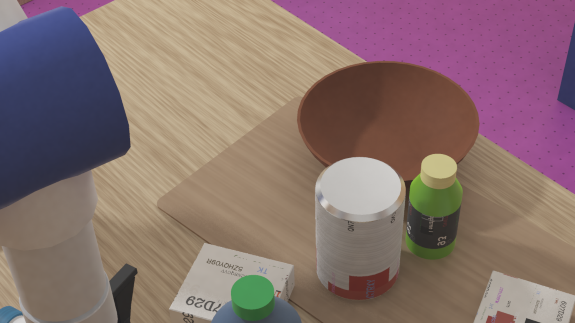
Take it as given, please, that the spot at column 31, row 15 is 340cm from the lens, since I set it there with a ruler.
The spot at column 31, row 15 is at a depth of 340cm.
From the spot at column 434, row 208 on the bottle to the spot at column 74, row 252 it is 45cm.
